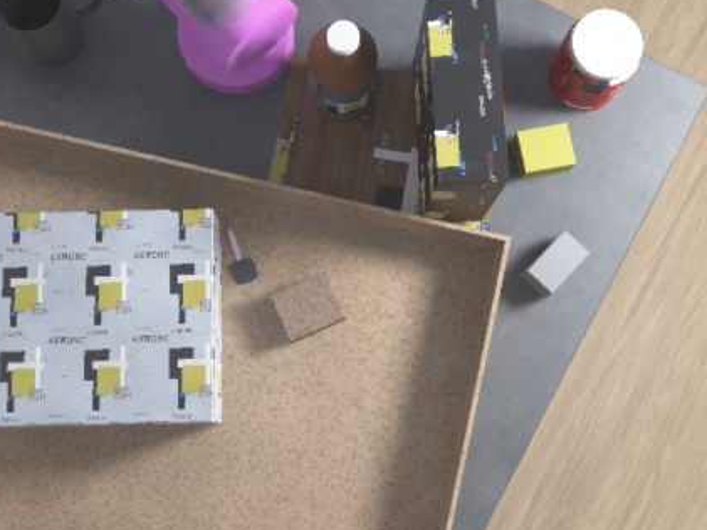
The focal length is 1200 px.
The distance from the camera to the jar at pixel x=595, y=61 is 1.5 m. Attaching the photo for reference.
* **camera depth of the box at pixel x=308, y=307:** 1.565 m.
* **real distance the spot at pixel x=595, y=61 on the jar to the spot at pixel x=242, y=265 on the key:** 0.531 m.
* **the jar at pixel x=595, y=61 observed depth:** 1.5 m.
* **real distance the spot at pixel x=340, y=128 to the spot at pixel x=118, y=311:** 0.4 m.
